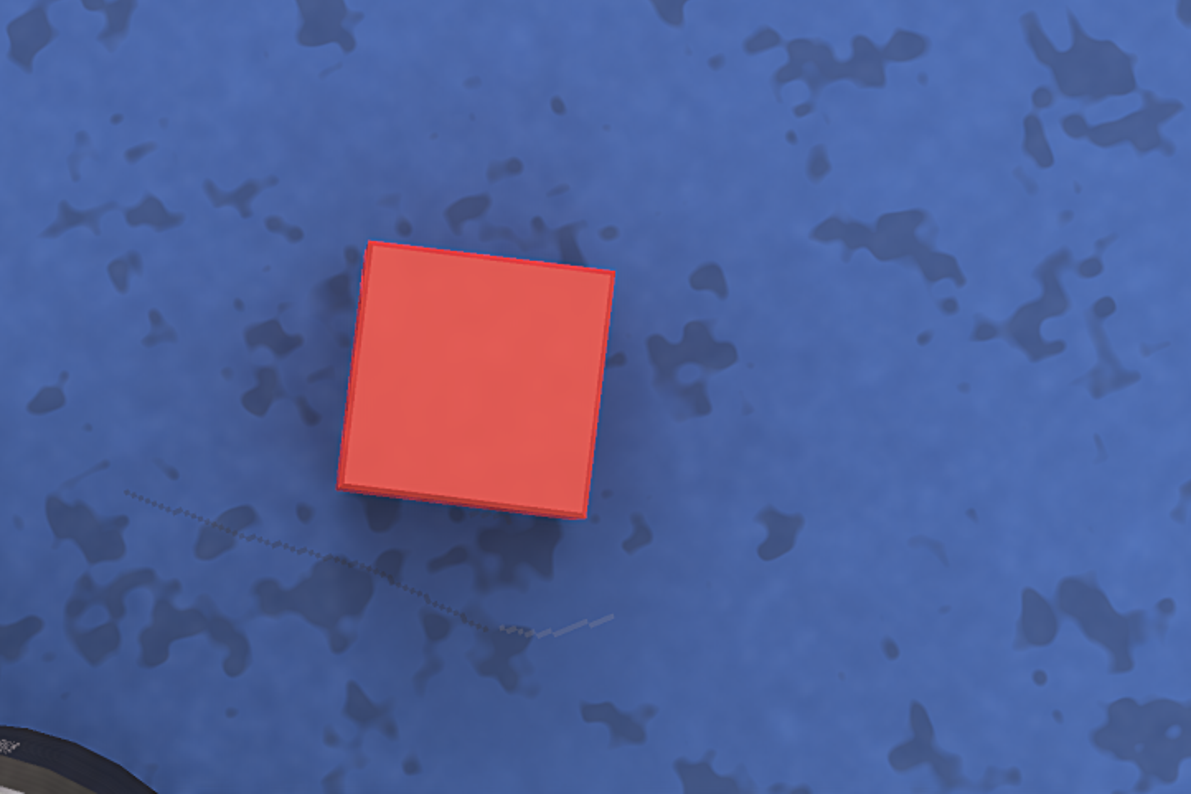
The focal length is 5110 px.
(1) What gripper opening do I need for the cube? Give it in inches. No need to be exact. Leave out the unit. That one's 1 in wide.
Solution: 1
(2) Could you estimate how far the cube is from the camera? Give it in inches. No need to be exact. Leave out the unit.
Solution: 21
